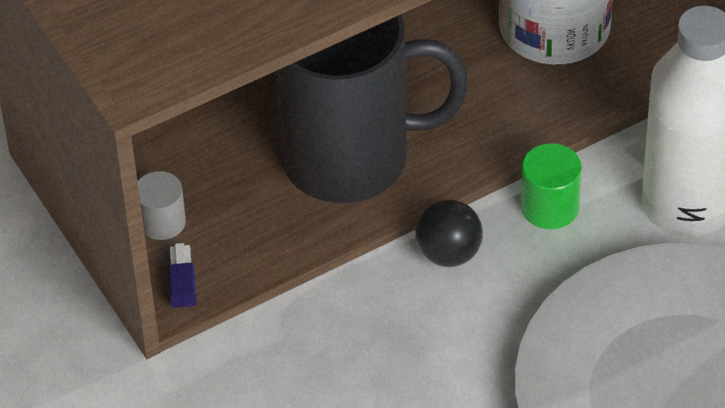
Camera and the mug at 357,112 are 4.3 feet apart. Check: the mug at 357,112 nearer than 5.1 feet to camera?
Yep.

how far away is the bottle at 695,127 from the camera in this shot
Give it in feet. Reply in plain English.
Seen from the camera, the bottle at 695,127 lies at a depth of 4.2 feet.

